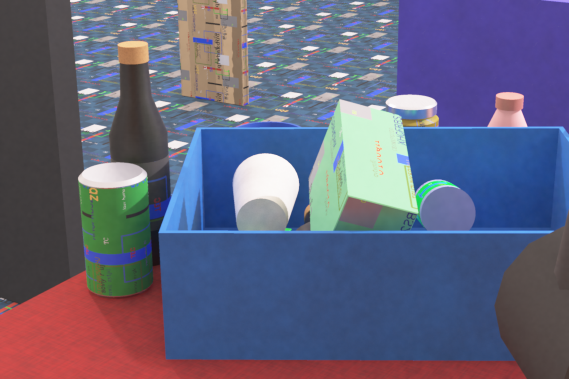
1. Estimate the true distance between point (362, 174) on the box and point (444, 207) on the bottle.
As the crow flies, point (362, 174) on the box to point (444, 207) on the bottle is 14.9 centimeters.
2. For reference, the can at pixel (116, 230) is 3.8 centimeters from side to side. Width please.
Edge to edge, the can at pixel (116, 230) spans 3.8 centimeters.
